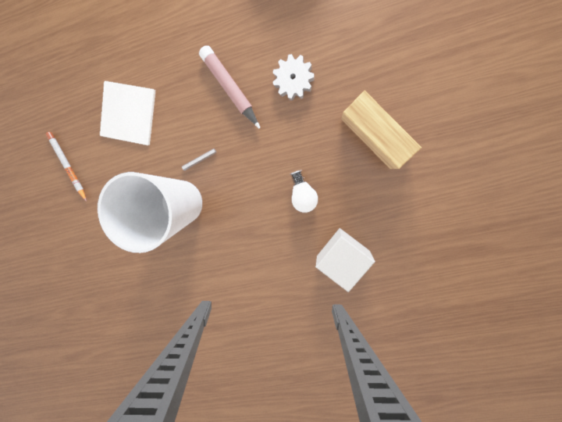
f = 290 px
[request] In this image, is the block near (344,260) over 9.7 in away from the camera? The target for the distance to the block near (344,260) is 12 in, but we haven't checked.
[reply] Yes.
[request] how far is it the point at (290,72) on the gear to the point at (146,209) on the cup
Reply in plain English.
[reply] Straight-line distance, the point at (290,72) on the gear to the point at (146,209) on the cup: 10.2 in.
